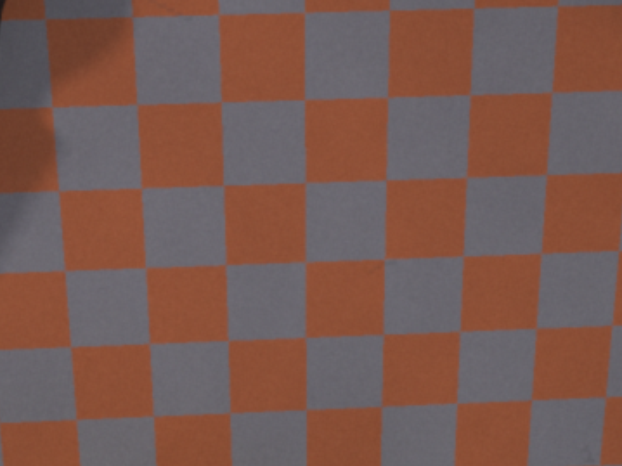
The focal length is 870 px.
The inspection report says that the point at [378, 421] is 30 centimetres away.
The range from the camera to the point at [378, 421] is 30 centimetres.
